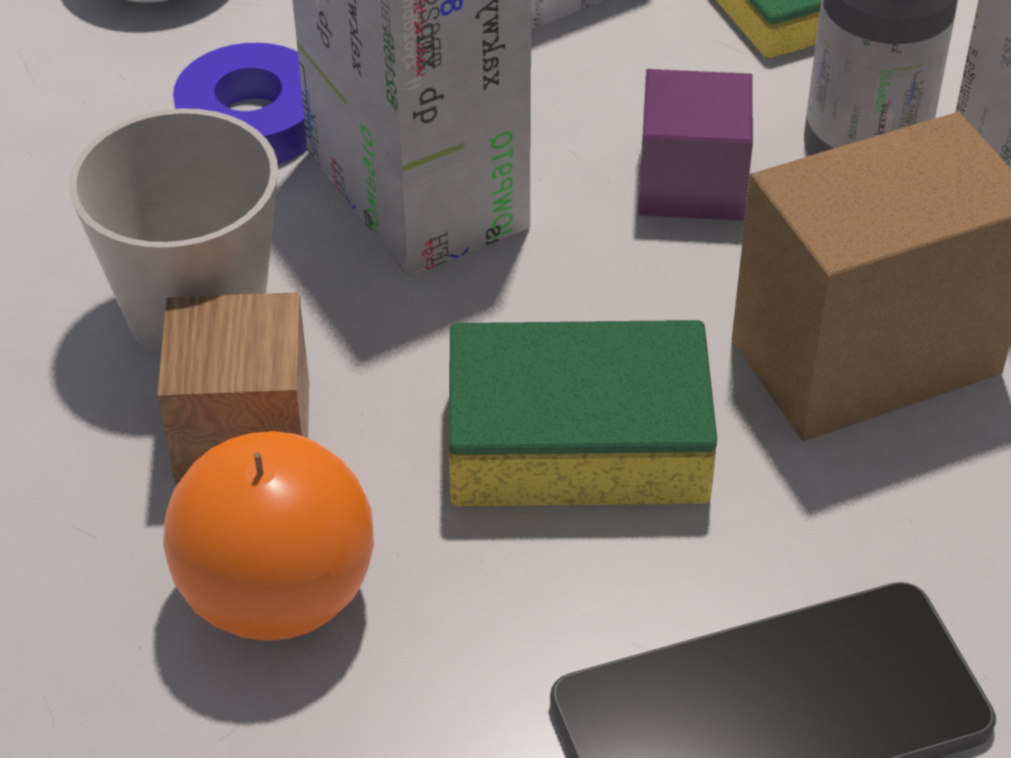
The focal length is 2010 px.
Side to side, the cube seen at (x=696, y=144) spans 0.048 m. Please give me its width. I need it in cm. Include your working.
True span = 4.8 cm (given)
There's nothing to calculate: the width is 4.8 cm.
